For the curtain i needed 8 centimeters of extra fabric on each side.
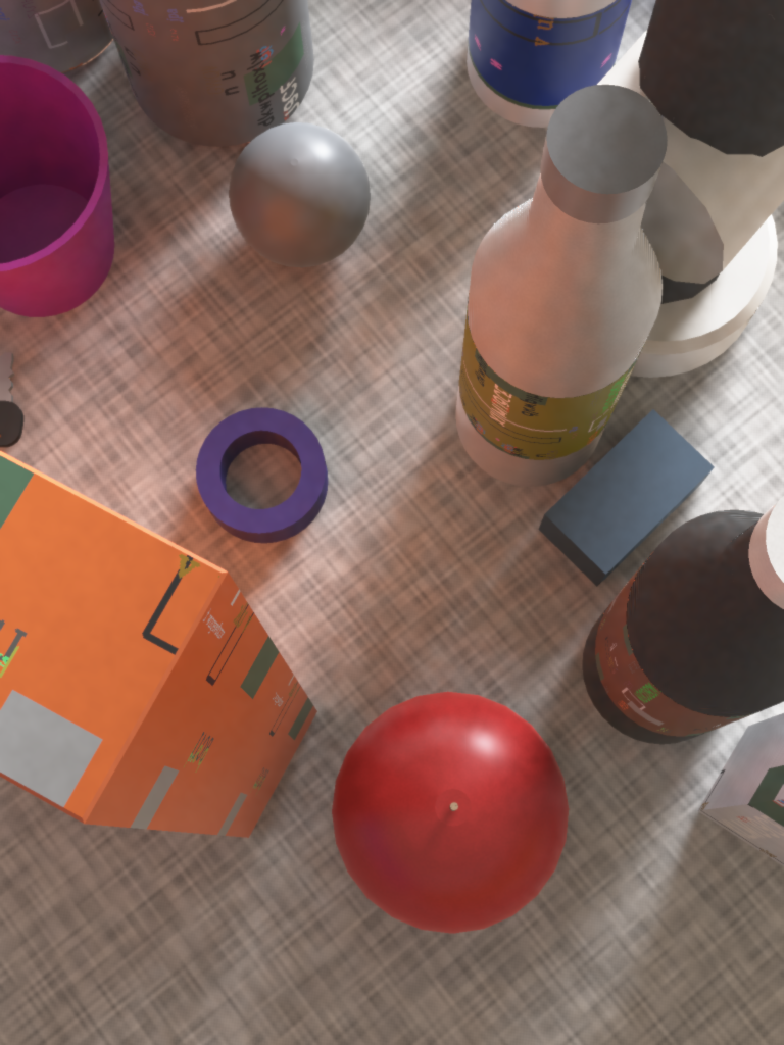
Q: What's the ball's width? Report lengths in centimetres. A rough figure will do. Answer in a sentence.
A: I'd estimate 6 centimeters.
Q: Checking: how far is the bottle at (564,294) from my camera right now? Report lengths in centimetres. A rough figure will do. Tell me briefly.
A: 41 centimeters.
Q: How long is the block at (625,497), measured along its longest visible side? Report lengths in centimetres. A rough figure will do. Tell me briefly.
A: Estimated 6 centimeters.
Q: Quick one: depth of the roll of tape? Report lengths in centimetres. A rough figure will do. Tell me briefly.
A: Somewhere near 56 centimeters.
